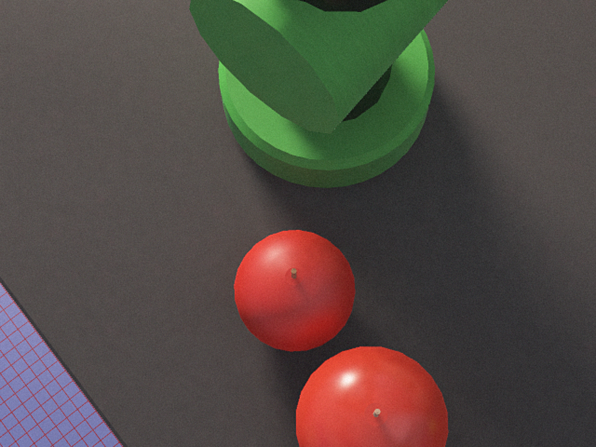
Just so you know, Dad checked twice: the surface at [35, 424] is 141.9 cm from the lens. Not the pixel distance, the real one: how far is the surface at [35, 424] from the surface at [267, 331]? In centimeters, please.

About 103 centimeters

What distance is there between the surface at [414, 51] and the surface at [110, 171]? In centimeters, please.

About 18 centimeters

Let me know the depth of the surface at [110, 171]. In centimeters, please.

About 55.3 centimeters

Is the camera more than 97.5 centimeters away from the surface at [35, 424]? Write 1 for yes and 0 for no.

1

